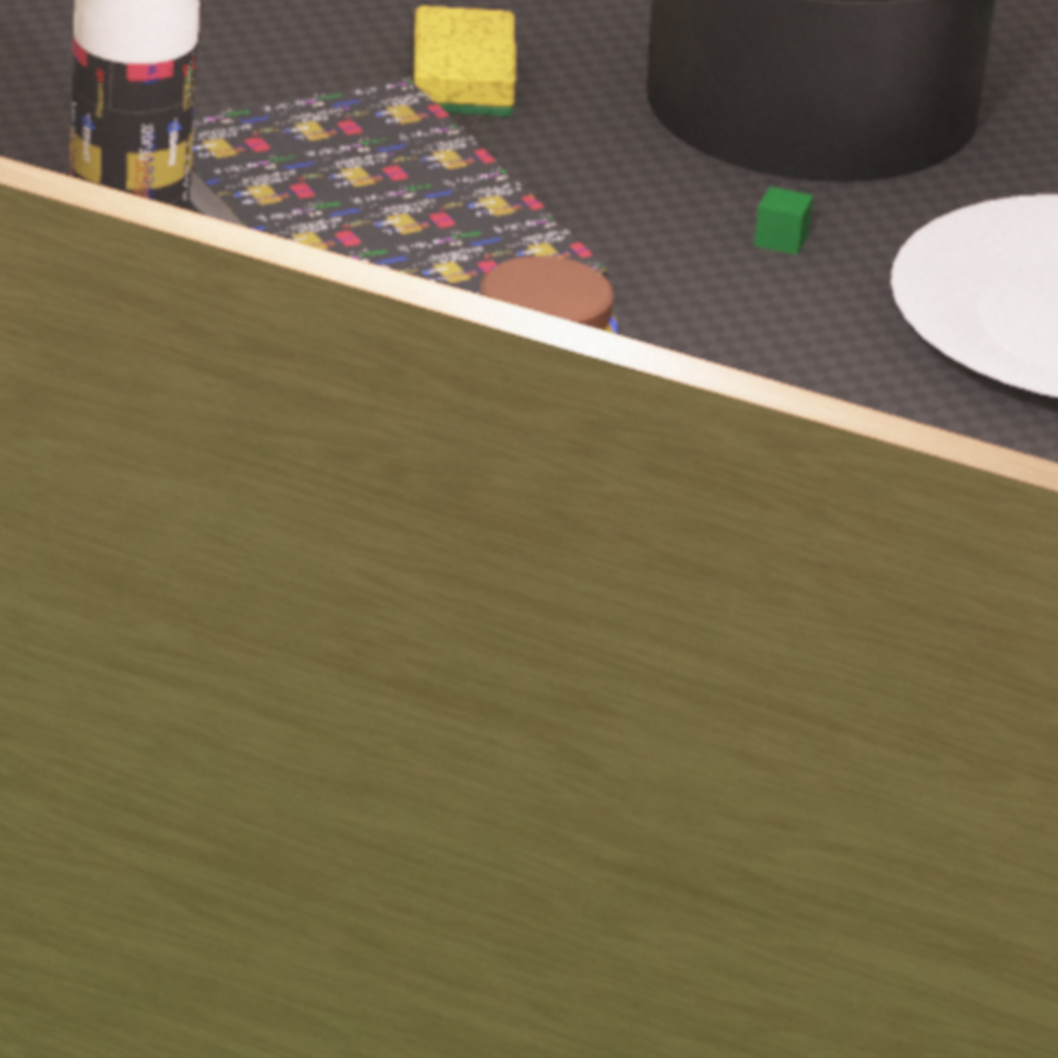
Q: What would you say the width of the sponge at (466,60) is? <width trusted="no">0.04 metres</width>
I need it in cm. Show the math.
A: Depth: about 317.3 cm
Endpoints: (416, 59), (512, 63)
Size in the image = sqrt((512 - 416)^2 + (63 - 59)^2) = 96 px
Focal length: about 5550 px
Real size = depth * size in the image / focal length = 317.3 * 96 / 5550 = 5.5 cm
